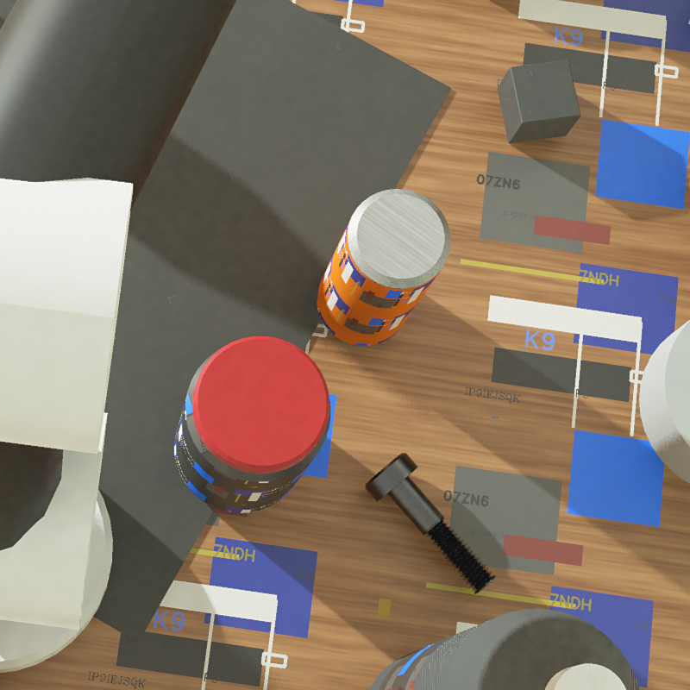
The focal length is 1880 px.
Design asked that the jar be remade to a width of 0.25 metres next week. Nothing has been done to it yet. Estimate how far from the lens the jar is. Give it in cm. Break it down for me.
Real size ≈ 7.3 cm
Edges: (184, 402), (320, 448)
Apparent size = √((320 − 184)² + (448 − 402)²) = 144 px
Depth = focal length × real size / apparent size = 1880 × 7.3 / 144 = 95.3 cm
